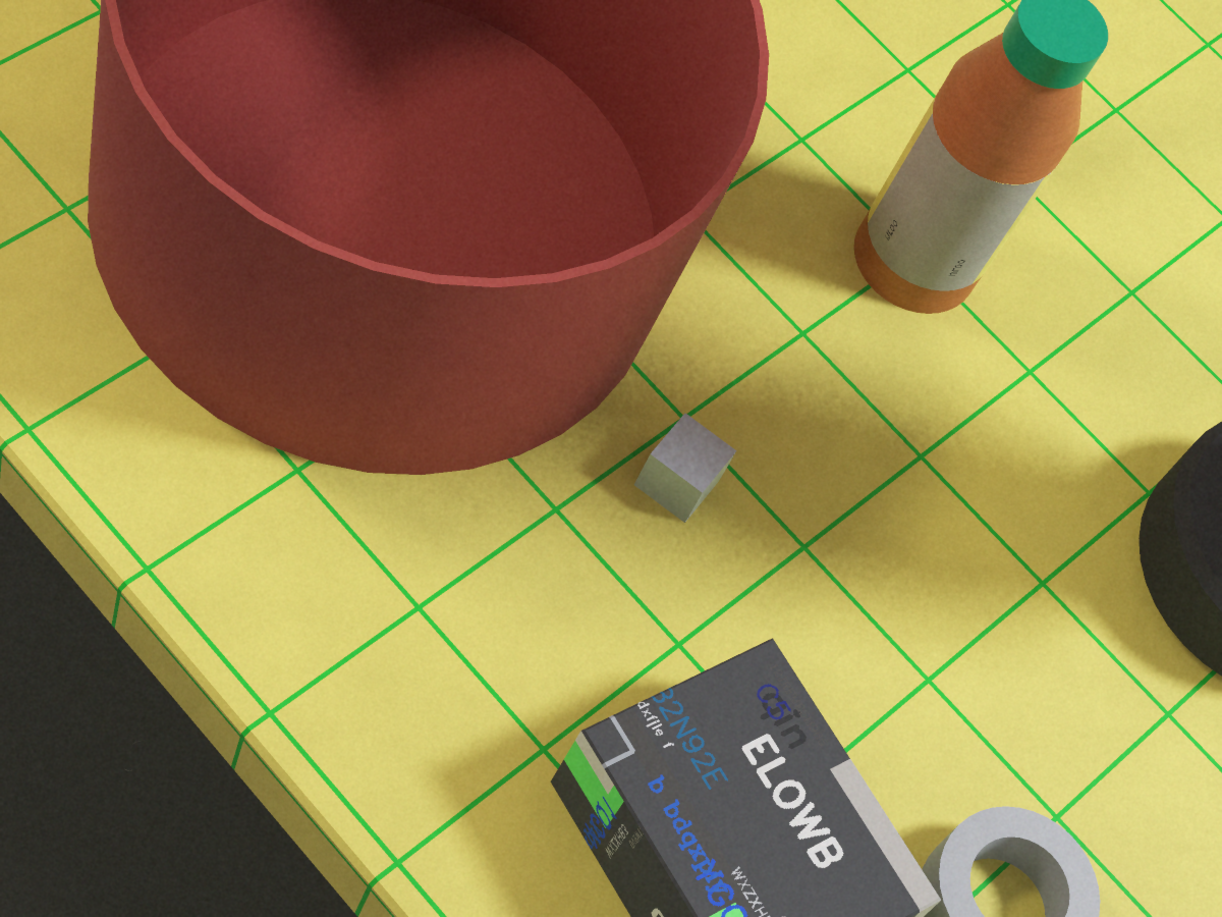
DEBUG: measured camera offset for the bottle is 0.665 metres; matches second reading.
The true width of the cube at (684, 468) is 0.018 metres.
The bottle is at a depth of 0.665 metres.
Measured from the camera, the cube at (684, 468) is 0.66 metres away.
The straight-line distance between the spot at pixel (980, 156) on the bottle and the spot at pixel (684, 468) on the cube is 0.115 metres.
